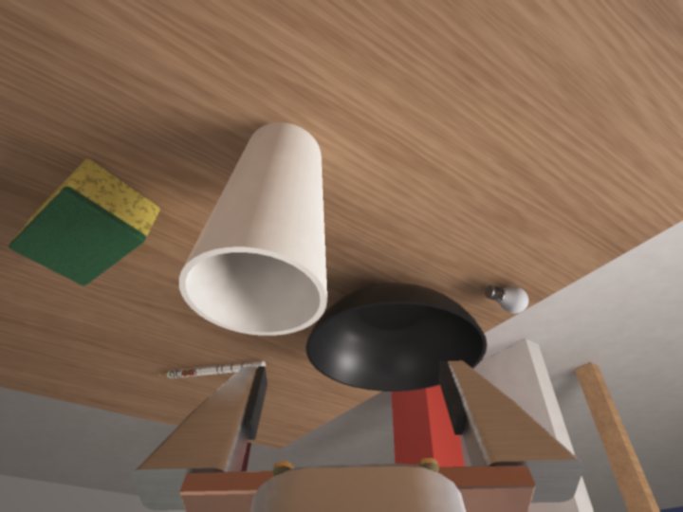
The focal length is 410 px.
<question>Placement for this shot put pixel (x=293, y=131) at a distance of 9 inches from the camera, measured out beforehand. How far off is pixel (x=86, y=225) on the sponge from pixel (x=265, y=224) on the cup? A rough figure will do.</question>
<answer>6 inches.</answer>
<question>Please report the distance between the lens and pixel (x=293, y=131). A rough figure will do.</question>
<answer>9 inches.</answer>
